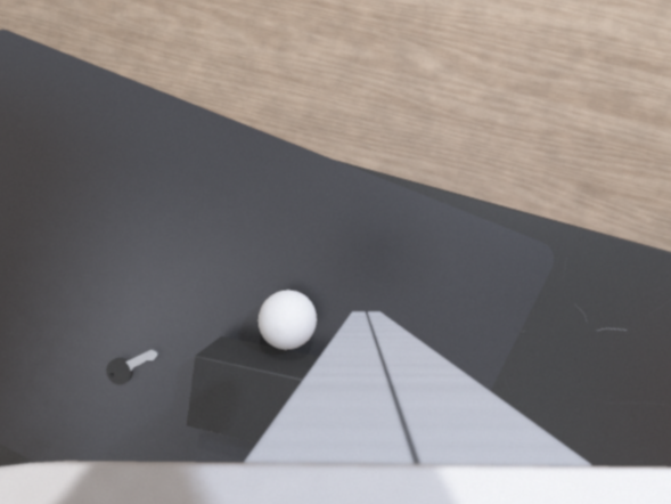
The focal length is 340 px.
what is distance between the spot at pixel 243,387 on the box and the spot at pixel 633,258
My estimate is 27.2 centimetres.
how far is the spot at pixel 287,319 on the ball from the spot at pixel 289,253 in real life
They're about 5.5 centimetres apart.
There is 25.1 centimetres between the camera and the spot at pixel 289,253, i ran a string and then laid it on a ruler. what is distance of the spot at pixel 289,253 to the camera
That's given as 25.1 centimetres.
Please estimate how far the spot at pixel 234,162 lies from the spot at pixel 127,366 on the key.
18.5 centimetres
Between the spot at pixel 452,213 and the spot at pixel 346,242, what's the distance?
I get 7.6 centimetres.
